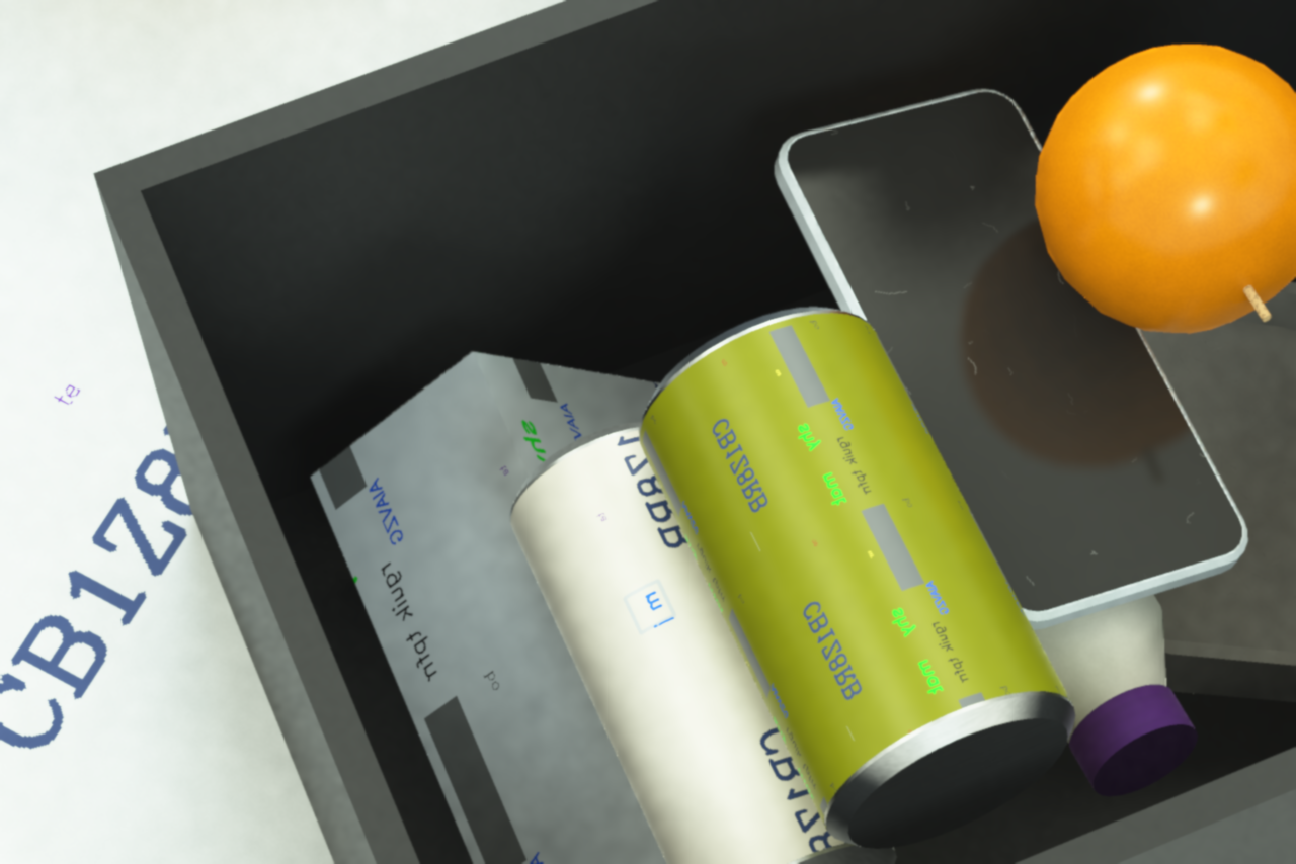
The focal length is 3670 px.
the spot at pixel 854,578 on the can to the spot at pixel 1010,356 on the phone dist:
115 mm
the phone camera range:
956 mm
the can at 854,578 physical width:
65 mm
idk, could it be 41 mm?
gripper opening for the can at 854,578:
65 mm
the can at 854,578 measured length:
134 mm
